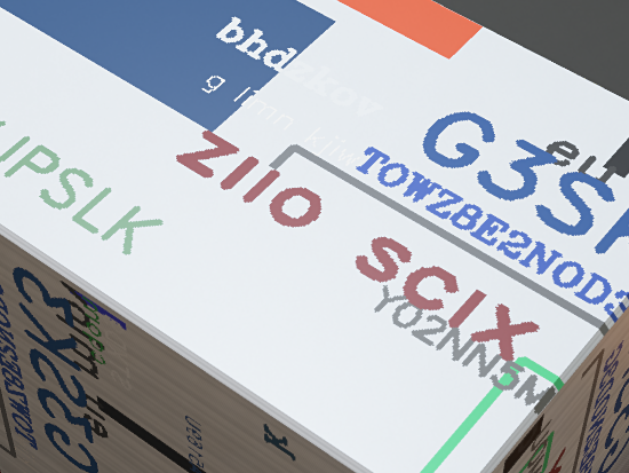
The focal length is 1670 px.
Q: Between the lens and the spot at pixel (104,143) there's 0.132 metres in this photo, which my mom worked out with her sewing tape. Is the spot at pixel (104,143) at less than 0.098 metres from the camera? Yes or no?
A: No
